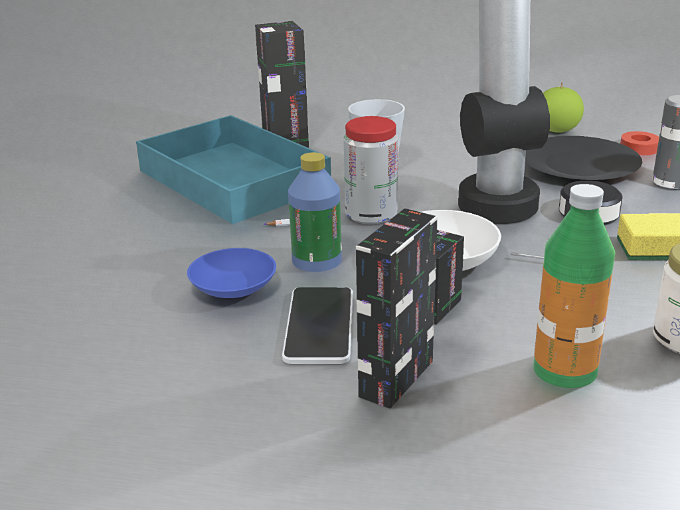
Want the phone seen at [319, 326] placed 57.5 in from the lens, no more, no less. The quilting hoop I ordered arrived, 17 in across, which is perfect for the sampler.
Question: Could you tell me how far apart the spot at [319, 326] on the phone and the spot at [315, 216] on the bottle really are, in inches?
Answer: 6.2 in.

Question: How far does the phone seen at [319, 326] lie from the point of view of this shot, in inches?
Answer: 38.3 in.

